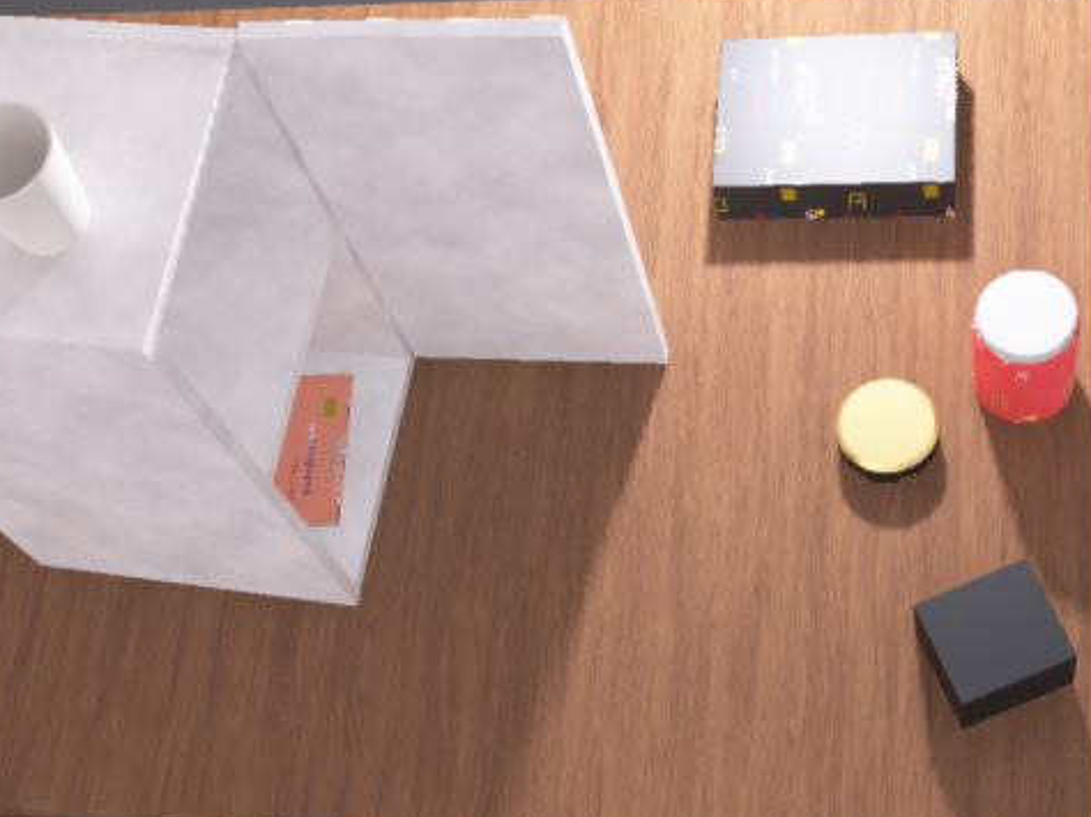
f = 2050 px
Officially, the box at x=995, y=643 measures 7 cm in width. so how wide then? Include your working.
True span = 7.0 cm (given)
No estimate is needed, so the answer is 7.0 cm.
